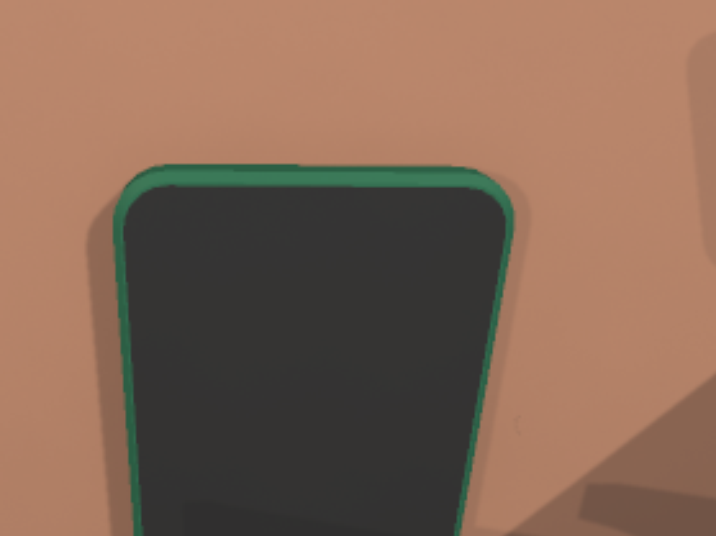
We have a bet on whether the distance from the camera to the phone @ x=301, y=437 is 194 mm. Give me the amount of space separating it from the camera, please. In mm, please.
140
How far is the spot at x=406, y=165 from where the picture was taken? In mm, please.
133
